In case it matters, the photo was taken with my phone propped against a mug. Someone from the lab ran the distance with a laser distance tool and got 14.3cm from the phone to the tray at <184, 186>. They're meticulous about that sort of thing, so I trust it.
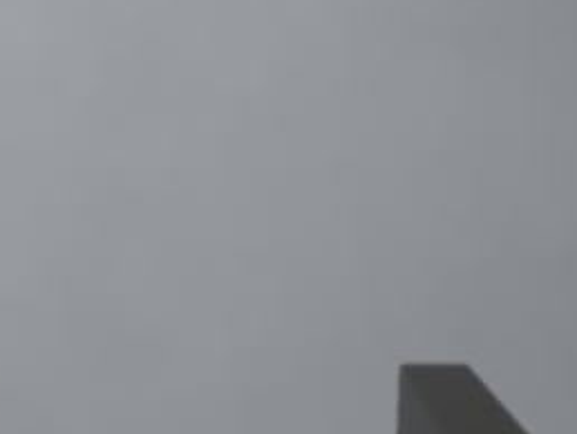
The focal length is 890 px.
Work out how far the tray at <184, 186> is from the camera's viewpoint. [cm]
14.3cm
